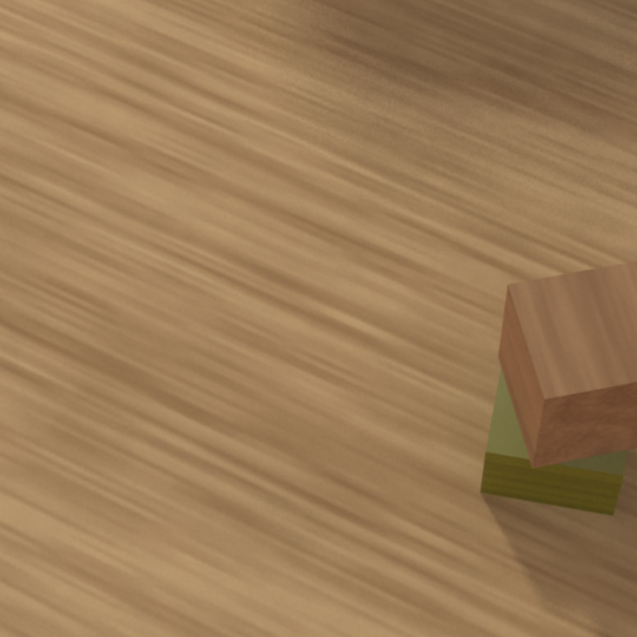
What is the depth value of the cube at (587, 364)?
About 49.8cm.
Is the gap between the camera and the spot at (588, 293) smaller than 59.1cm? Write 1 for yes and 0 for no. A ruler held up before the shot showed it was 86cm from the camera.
0
